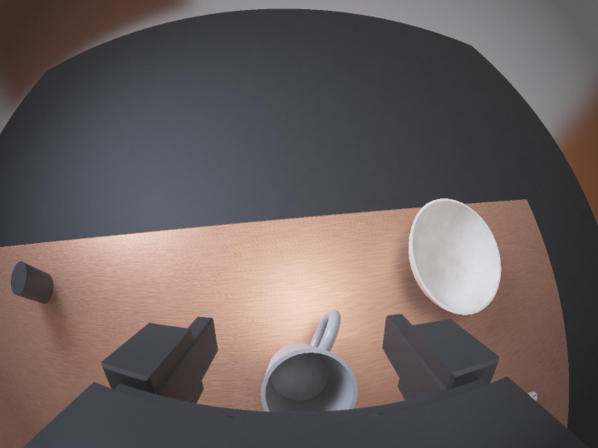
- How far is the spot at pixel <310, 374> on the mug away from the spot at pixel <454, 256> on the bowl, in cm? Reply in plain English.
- From the spot at pixel <310, 374> on the mug to the spot at pixel <454, 256> on the bowl it is 24 centimetres.
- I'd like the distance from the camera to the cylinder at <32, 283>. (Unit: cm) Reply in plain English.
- In camera coordinates, the cylinder at <32, 283> has a depth of 19 centimetres.
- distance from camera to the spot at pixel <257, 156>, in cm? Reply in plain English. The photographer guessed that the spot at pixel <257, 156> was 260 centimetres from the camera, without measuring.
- The z-distance from the camera to the spot at pixel <257, 156> is 152 centimetres.
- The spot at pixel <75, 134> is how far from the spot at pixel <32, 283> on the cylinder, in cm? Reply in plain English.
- The Euclidean distance from the spot at pixel <32, 283> on the cylinder to the spot at pixel <75, 134> measures 244 centimetres.
